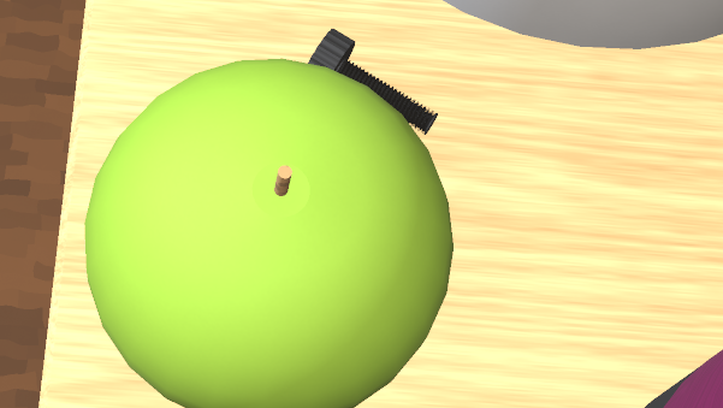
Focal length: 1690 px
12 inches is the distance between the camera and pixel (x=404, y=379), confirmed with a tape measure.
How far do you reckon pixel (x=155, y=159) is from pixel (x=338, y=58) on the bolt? 2.4 inches
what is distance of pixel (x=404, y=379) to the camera 12 inches
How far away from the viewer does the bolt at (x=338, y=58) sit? 12.2 inches
